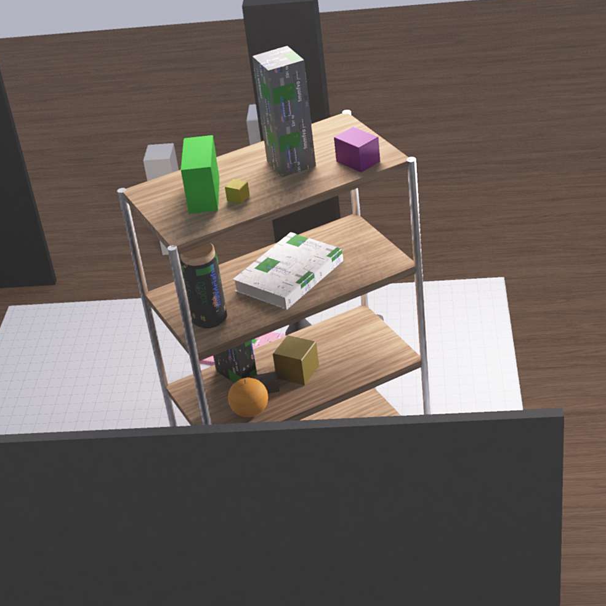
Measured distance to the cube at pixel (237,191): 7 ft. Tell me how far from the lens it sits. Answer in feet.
7 ft
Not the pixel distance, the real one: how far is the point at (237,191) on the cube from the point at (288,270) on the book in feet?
0.8 ft
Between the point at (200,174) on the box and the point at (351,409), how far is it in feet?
2.7 ft
